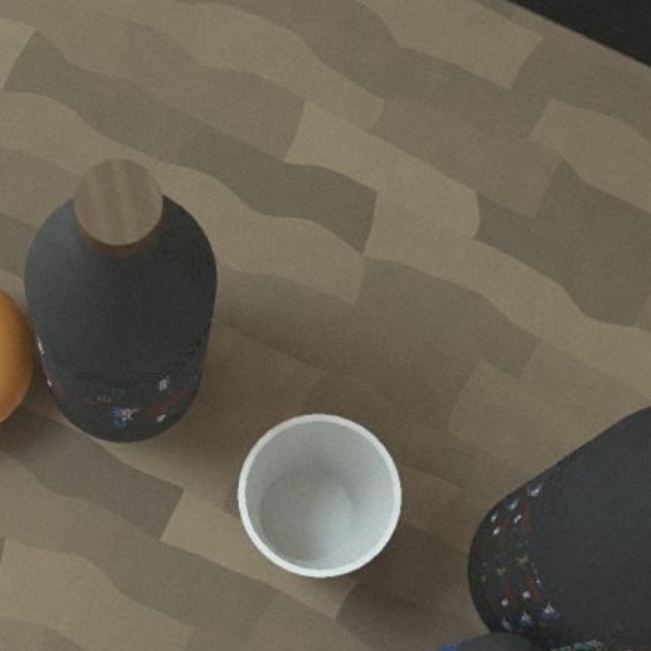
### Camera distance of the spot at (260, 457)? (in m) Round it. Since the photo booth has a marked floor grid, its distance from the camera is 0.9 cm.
I think there's been a mix-up: it looks like 0.9 m, not 0.9 cm.

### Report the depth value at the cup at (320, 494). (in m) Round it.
0.96 m

